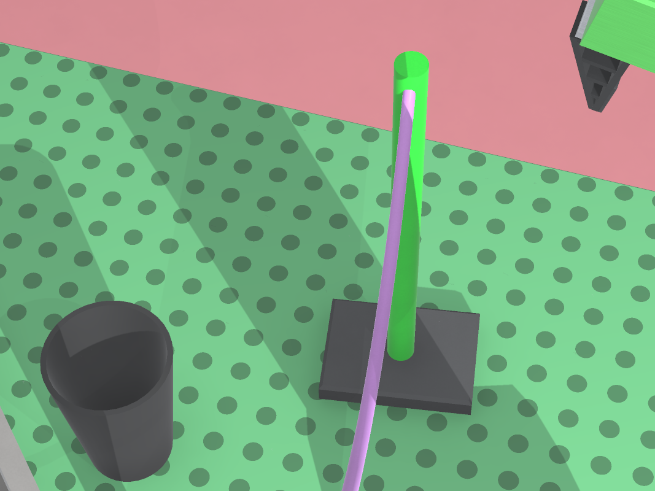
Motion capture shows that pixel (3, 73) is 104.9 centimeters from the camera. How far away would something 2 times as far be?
209.8 centimeters.

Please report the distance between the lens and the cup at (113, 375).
About 87.1 centimeters.

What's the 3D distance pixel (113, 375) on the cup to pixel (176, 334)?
About 6.8 centimeters.

